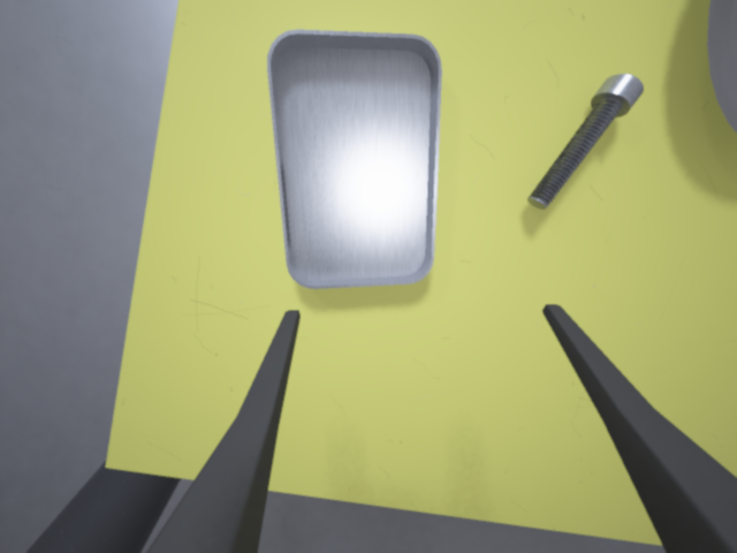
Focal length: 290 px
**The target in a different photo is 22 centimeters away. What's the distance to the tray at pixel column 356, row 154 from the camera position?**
19.9 centimeters or so.

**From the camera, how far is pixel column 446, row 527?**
I'd estimate 137.2 centimeters.

